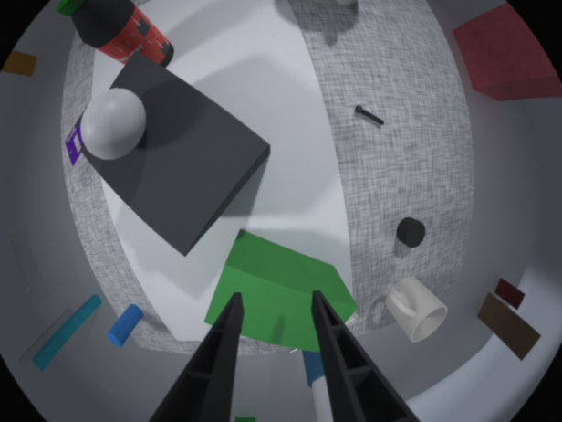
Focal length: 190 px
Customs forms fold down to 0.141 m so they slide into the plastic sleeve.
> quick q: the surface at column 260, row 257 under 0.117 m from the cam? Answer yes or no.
No
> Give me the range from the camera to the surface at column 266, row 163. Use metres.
Roughly 0.192 m
